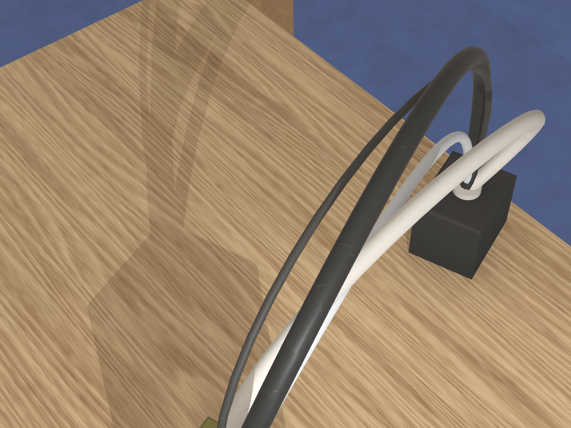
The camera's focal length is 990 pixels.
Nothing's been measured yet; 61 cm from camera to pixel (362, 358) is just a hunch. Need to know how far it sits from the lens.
74.1 cm
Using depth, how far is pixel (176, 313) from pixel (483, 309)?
23.8 cm
